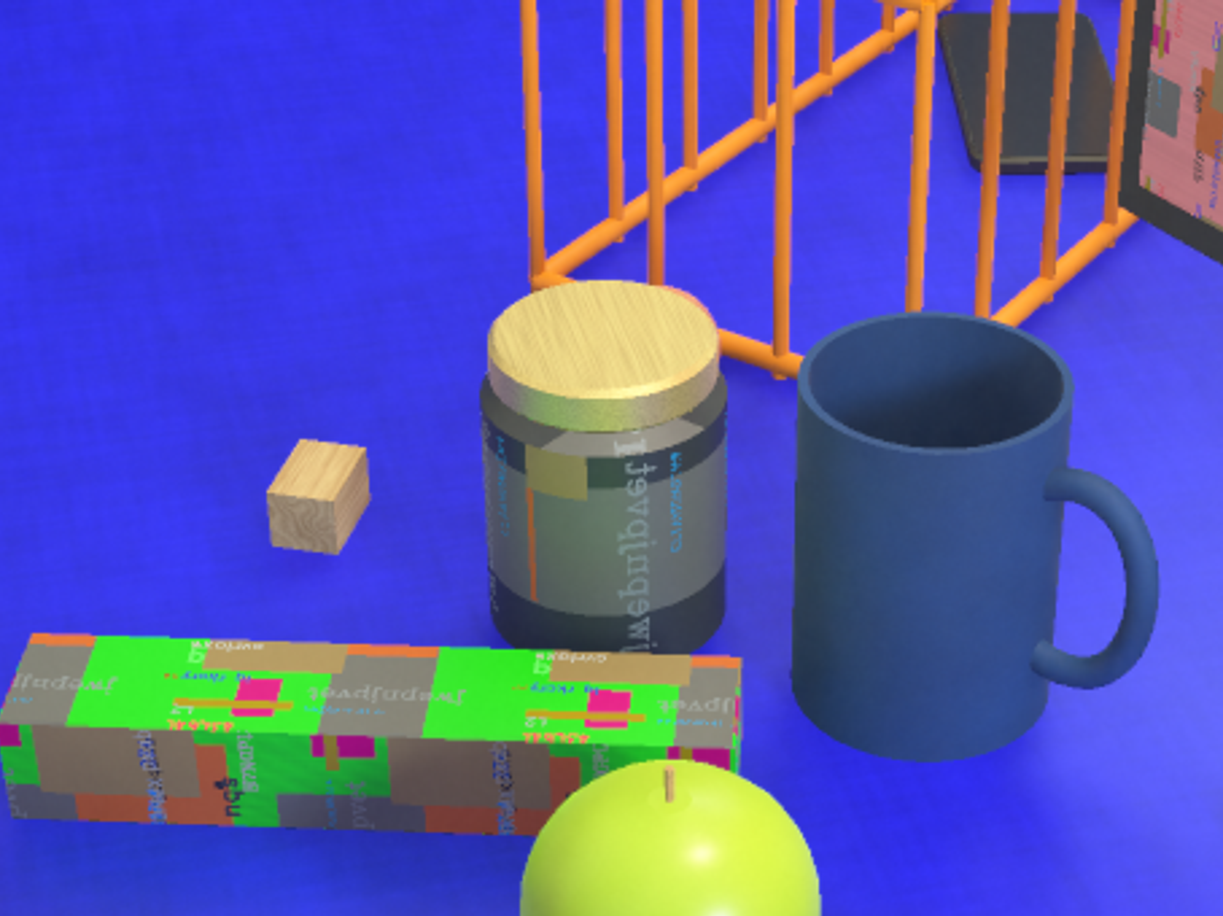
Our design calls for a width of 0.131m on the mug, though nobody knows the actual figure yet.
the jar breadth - 0.073m.
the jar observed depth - 0.9m.
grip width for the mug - 0.105m.
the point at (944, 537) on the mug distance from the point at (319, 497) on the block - 0.231m.
